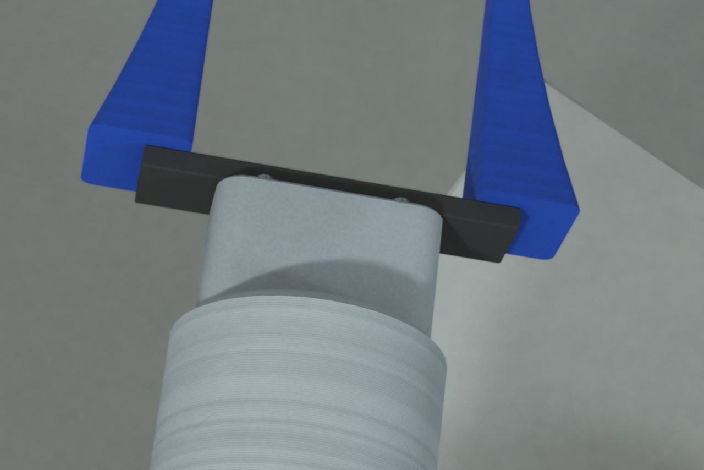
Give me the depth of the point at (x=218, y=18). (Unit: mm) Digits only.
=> 1989
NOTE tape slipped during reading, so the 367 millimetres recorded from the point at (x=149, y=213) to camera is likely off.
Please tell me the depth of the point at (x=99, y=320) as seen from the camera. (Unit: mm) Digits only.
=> 1928
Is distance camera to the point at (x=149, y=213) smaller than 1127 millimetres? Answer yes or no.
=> no
